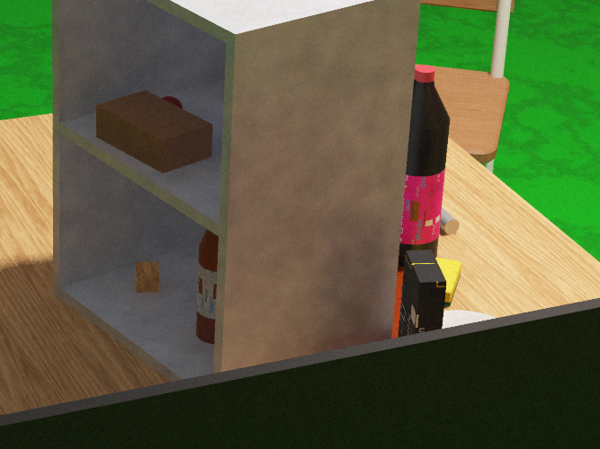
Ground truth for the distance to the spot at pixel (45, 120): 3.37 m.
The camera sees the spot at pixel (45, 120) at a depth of 3.37 m.
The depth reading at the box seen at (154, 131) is 2.57 m.
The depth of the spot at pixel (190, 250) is 2.94 m.
